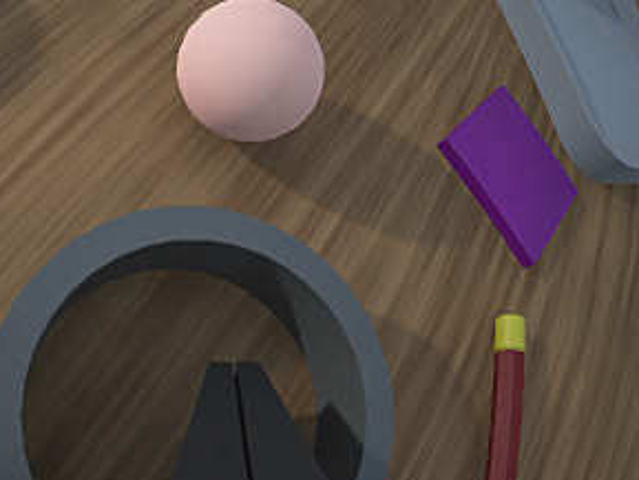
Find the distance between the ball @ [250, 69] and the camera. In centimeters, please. approximately 12.8cm
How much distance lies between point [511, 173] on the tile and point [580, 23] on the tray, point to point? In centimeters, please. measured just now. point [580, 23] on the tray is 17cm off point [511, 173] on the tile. 17cm
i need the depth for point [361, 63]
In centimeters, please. approximately 19.9cm
